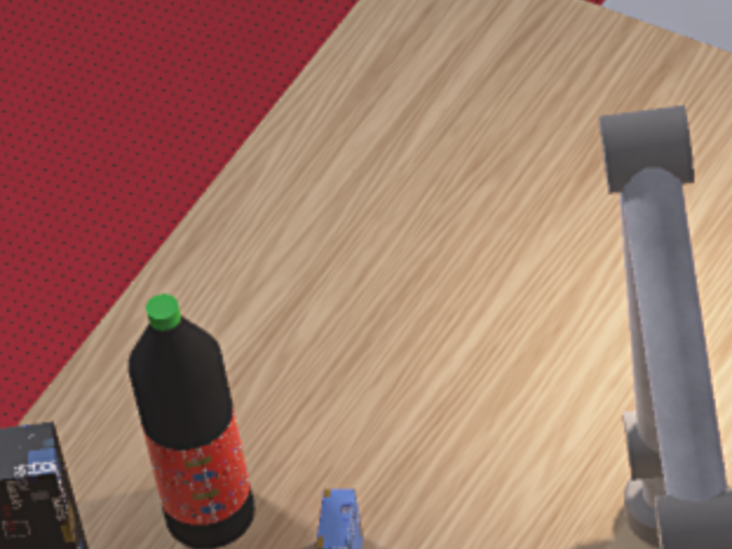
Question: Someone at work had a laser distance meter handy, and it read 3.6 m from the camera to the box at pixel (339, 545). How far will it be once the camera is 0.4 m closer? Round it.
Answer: Going by the figure you gave, it's 3.2 m.

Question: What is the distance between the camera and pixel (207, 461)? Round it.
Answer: 3.6 m from the camera.

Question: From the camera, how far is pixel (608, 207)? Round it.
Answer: 3.9 m from the camera.

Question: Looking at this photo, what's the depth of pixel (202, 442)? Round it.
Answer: Depth: 3.6 m.

